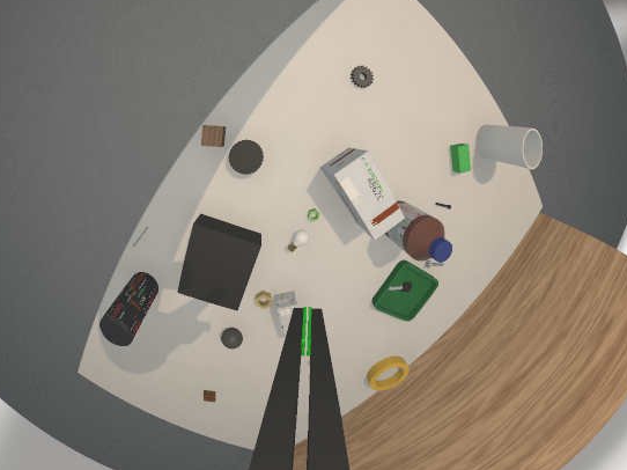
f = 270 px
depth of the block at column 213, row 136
31 cm
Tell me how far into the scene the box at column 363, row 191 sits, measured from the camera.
32 cm
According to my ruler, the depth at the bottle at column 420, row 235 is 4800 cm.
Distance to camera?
I think there's been a mix-up: it looks like 33 cm, not 4800 cm.
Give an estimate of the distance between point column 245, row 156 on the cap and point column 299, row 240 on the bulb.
14 cm
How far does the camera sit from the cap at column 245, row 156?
33 cm
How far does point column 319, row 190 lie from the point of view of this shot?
39 cm
